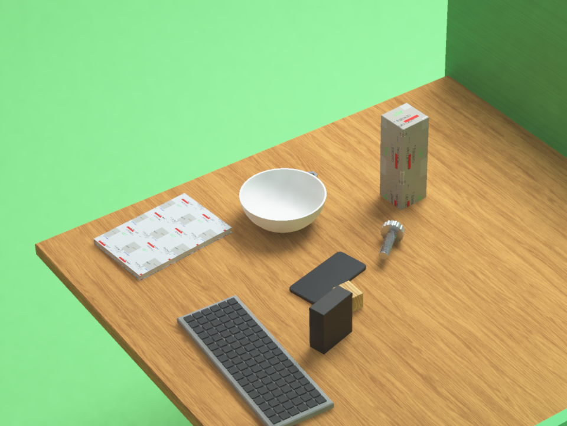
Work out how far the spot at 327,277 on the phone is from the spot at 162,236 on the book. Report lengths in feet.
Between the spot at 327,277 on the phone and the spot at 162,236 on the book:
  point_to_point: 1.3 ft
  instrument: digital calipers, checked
1.3 ft
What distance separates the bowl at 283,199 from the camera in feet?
12.9 ft
